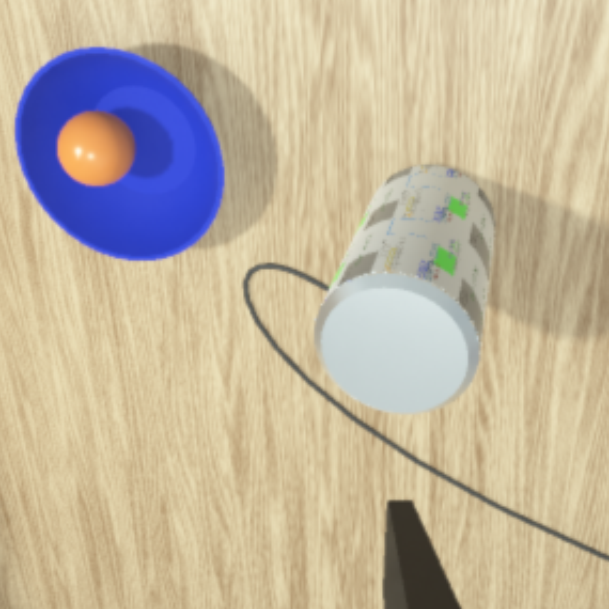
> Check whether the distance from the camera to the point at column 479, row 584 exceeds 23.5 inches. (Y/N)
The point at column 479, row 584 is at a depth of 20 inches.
N
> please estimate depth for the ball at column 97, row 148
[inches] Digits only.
14.6
